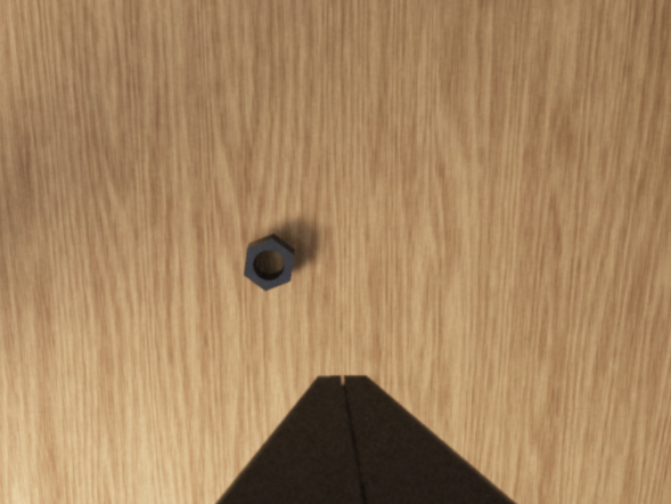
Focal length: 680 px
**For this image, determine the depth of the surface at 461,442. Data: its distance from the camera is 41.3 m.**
About 41.3 centimetres, going by the photo. Is 41.3 m a typo?

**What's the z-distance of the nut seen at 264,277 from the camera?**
37.4 centimetres.

